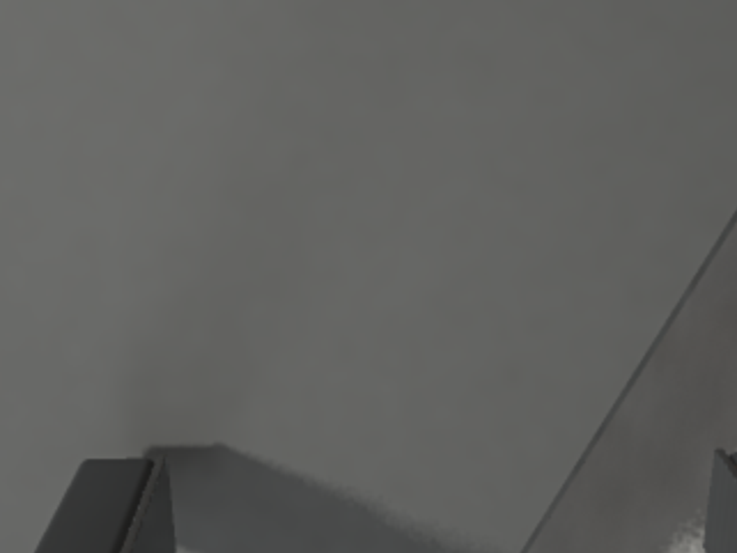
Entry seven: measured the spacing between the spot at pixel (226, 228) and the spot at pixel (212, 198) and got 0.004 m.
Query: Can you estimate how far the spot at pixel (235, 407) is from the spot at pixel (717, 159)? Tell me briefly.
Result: 0.067 m
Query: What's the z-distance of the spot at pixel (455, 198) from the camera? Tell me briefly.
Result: The depth is 0.12 m.
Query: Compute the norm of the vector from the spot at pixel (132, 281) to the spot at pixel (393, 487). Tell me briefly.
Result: It comes to 0.044 m.
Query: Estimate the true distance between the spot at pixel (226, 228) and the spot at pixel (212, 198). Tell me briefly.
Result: It comes to 0.004 m.
